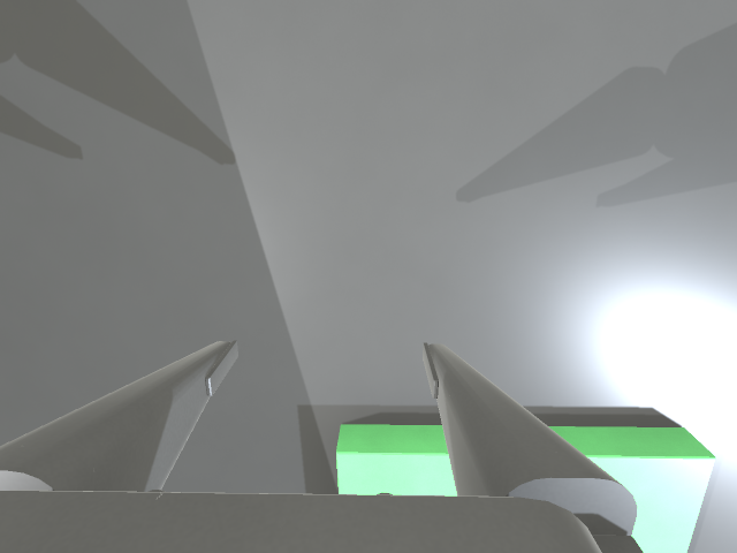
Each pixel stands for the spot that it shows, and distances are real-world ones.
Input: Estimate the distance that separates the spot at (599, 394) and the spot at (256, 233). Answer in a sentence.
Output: Between the spot at (599, 394) and the spot at (256, 233), the distance is 24 cm.
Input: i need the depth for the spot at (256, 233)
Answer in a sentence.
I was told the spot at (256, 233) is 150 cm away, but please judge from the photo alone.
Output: Measured from the camera, the spot at (256, 233) is 23.1 cm away.
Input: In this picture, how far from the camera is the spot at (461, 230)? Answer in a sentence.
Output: The z-distance from the camera to the spot at (461, 230) is 22.5 cm.
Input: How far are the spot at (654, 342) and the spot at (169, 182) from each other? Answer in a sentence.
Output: A string stretched from the spot at (654, 342) to the spot at (169, 182) would measure 30.6 cm.
